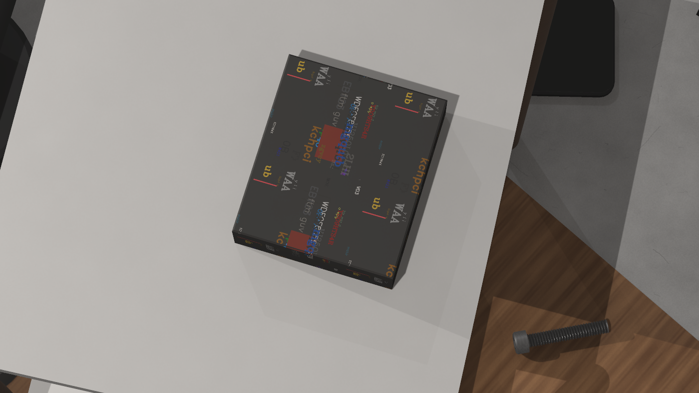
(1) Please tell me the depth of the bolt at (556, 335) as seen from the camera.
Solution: 1620 millimetres from the camera.
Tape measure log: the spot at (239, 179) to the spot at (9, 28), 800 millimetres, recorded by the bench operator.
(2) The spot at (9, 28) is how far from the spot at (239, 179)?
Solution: It comes to 800 millimetres.
